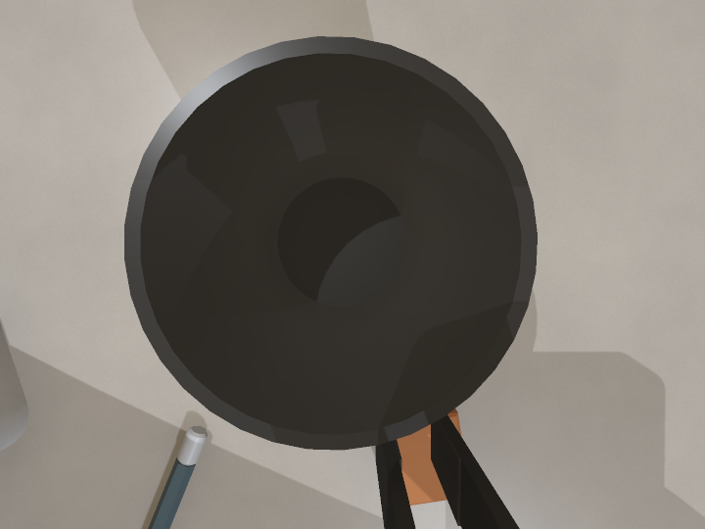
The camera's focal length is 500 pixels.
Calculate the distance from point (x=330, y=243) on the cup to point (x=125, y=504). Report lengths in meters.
roughly 0.129 m
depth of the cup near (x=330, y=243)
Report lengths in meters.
roughly 0.183 m
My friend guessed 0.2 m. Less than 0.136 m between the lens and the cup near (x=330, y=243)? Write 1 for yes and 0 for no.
0
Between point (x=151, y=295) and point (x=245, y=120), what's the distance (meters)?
roughly 0.042 m
